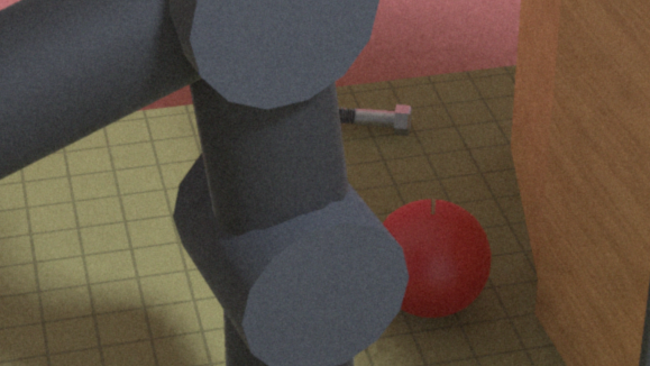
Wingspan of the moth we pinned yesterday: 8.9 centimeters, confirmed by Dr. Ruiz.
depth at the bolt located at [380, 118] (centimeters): 117.7
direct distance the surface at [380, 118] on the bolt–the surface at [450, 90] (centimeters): 8
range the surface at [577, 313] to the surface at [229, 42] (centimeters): 34.8
